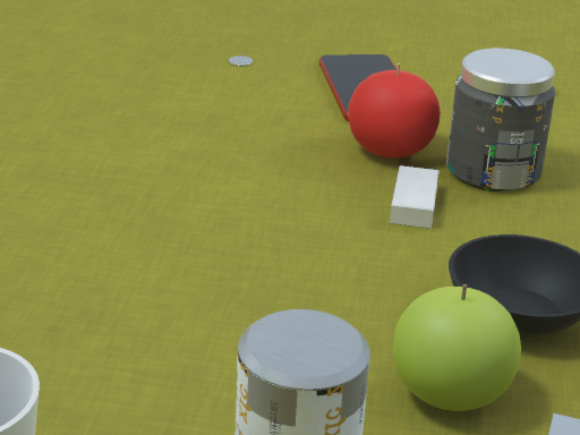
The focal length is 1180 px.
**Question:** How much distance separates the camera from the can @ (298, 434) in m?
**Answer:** 0.575 m.

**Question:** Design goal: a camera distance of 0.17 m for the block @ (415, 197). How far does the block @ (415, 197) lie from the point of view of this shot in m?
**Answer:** 0.95 m.

